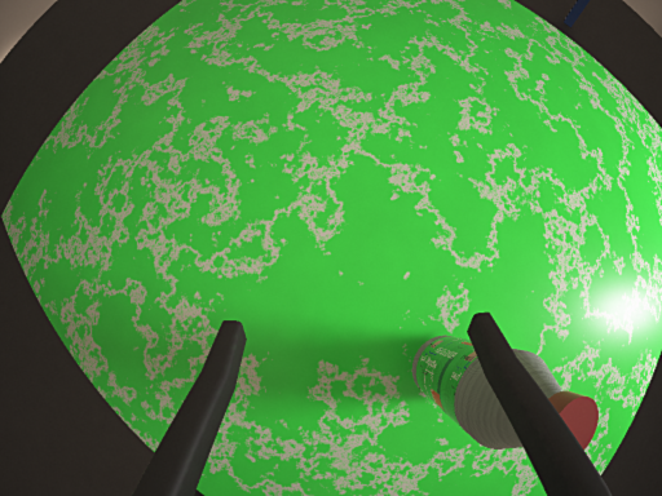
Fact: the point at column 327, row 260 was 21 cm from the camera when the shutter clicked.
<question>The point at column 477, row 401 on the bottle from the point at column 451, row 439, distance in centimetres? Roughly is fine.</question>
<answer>12 cm</answer>
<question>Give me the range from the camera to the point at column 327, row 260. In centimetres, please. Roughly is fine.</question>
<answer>The camera is 21 cm from the point at column 327, row 260.</answer>
